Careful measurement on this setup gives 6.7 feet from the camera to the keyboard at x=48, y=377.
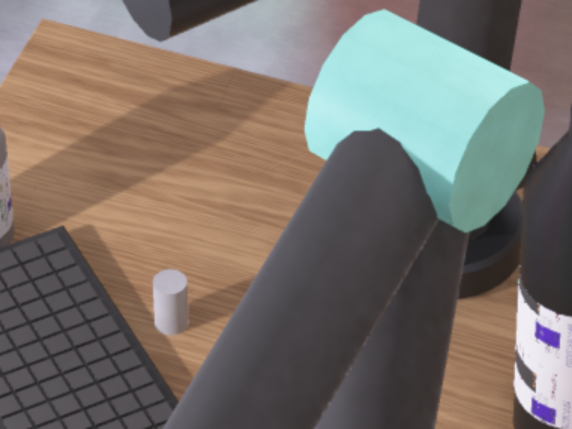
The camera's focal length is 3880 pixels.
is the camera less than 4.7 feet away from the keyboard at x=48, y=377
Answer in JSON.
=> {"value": false}
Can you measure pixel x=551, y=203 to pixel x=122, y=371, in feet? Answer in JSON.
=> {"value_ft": 0.9}
